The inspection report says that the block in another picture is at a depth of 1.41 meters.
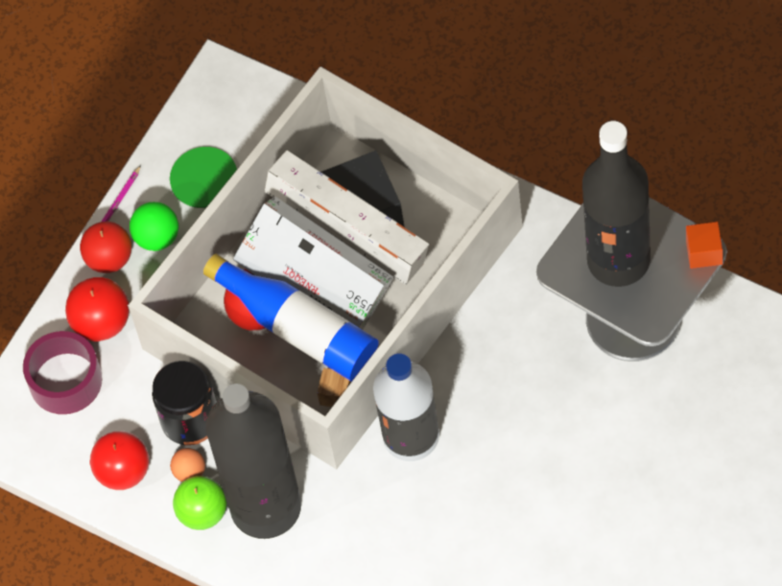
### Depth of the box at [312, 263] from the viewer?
4.31 meters.

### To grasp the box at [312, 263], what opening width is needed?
0.08 meters.

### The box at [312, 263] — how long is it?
0.18 meters.

